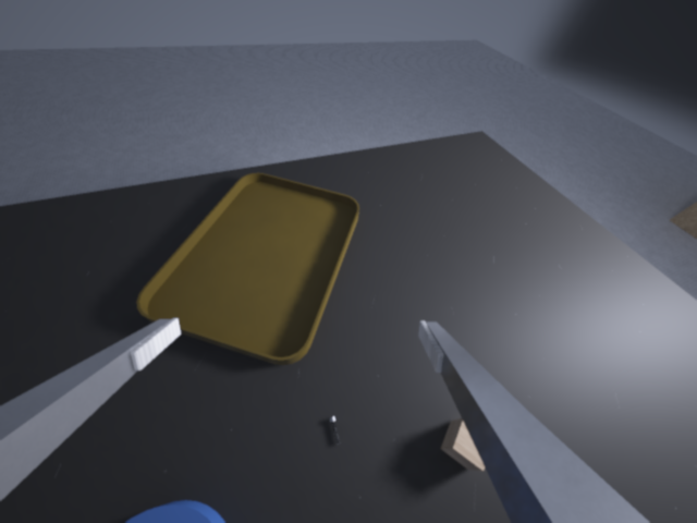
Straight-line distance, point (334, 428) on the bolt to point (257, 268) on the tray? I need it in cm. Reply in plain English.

Roughly 22.2 cm.

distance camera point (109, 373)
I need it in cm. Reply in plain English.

Approximately 8.5 cm.

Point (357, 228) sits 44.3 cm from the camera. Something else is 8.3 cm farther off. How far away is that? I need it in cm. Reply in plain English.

Going by the figure you gave, it's 52.6 cm.

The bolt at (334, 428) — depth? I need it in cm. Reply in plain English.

That's 26.9 cm.

